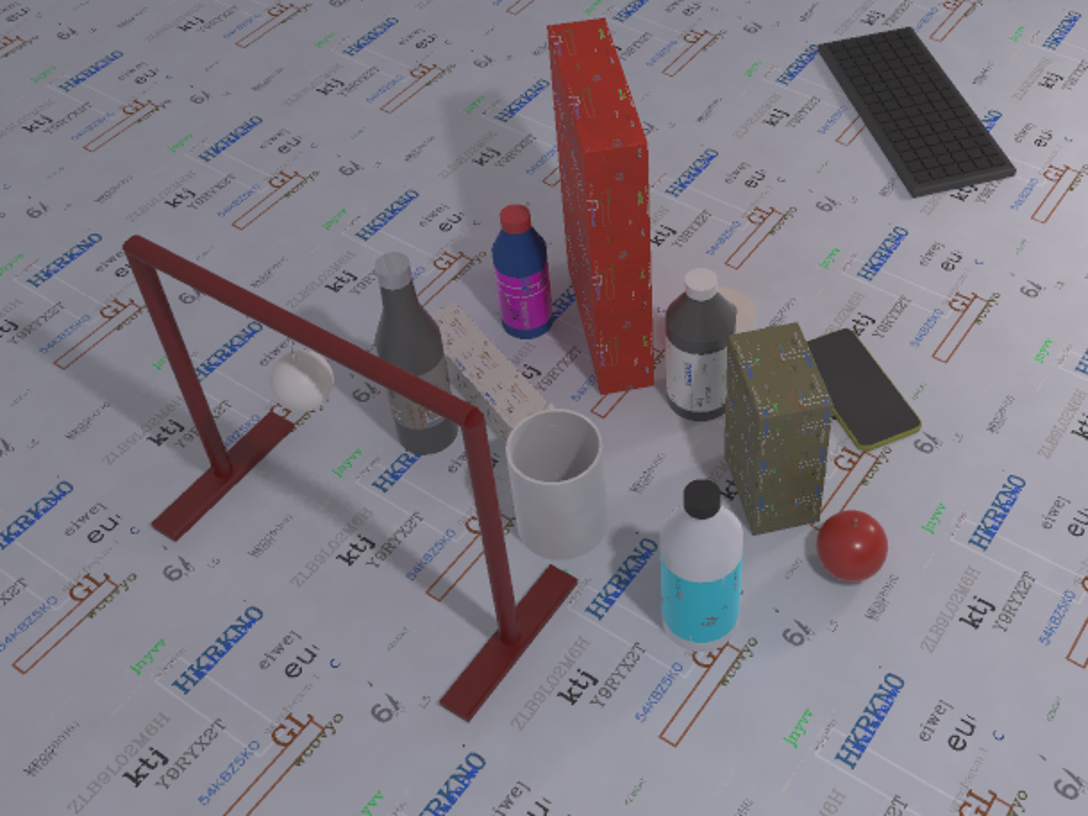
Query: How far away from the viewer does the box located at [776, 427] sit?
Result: It's about 1179 mm away.
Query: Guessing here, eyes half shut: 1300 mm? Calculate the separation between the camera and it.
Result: 1179 mm or so.
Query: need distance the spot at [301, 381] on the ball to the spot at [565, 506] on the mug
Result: Roughly 262 mm in a straight line.
